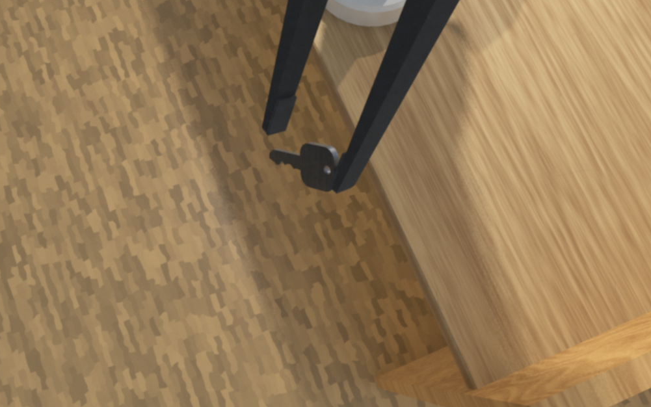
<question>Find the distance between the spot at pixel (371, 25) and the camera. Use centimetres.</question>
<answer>65.6 cm</answer>
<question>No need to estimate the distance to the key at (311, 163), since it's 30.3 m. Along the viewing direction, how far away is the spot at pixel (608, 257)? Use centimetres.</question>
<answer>61.4 cm</answer>
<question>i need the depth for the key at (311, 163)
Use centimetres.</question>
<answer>That 30.3 m doesn't fit this picture. I'd estimate 30.3 cm.</answer>
